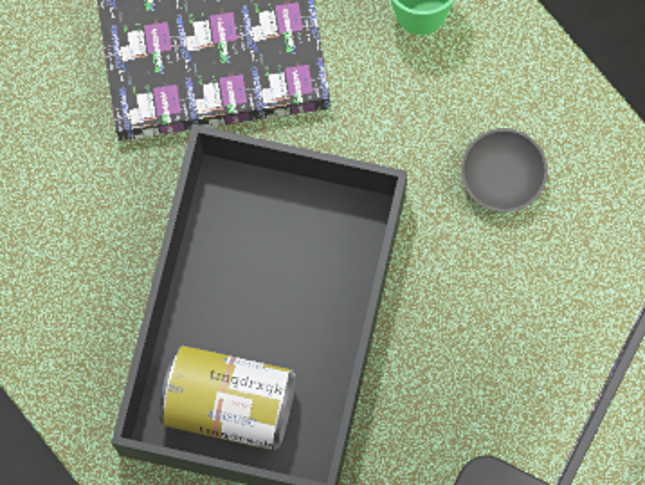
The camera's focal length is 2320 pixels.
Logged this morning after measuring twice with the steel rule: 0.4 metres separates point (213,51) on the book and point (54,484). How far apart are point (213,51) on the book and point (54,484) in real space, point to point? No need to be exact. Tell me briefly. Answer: It comes to 0.4 metres.
